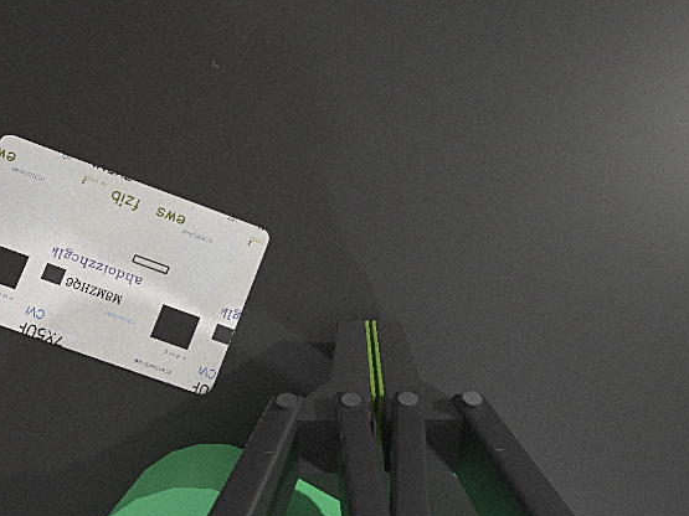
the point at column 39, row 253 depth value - 15.3cm
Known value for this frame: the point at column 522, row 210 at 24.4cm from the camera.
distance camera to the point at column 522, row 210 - 24.4cm
